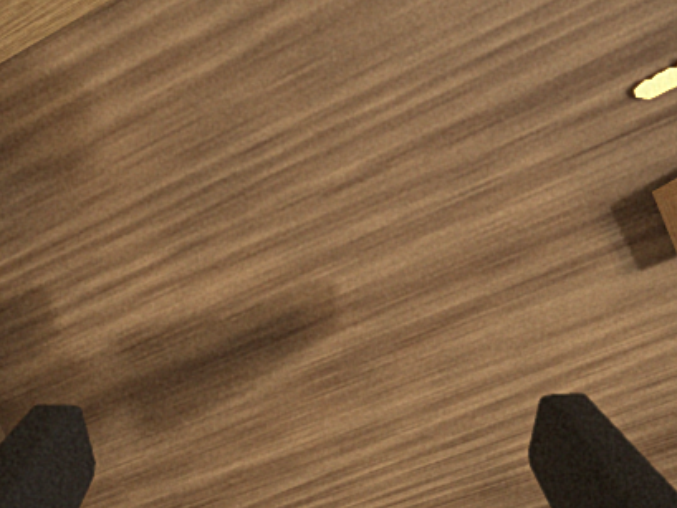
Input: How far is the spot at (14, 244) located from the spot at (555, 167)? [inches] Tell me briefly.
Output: roughly 6.5 inches
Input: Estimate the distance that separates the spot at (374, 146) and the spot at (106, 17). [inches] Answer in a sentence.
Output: My estimate is 3.1 inches.
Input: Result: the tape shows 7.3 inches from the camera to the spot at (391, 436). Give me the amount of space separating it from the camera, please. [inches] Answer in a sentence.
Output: It's 7.3 inches away.
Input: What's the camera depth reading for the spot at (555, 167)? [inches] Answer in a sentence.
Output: That's 5.9 inches.
